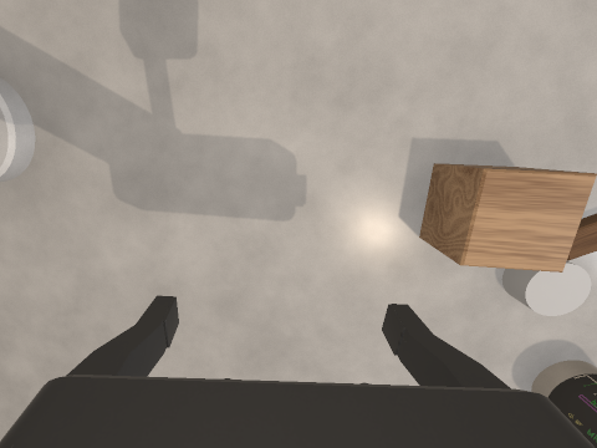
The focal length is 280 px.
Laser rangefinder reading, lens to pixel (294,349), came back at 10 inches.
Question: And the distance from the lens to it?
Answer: Depth: 10 inches.

